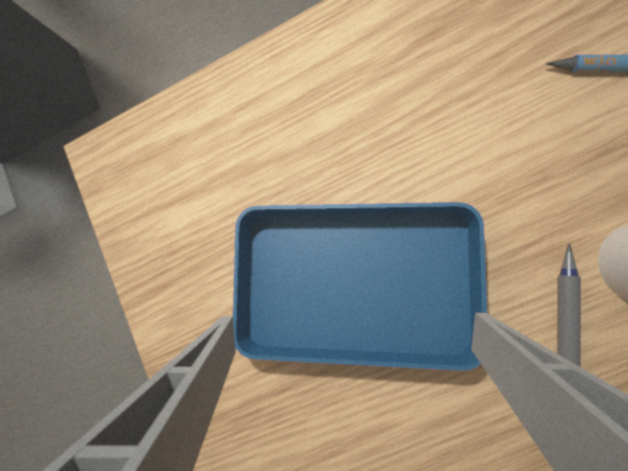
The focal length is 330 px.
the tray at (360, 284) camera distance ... 0.318 metres.
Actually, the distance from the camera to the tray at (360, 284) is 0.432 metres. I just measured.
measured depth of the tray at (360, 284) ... 0.432 metres.
